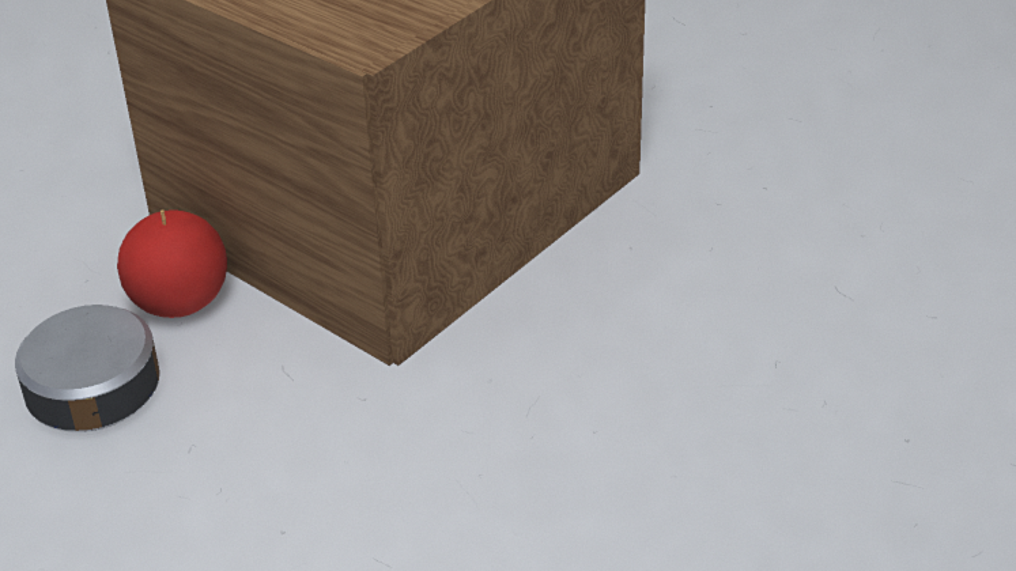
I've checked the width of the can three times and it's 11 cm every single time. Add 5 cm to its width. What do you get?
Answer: 16 cm.
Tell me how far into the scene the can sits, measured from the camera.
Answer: 122.2 cm.
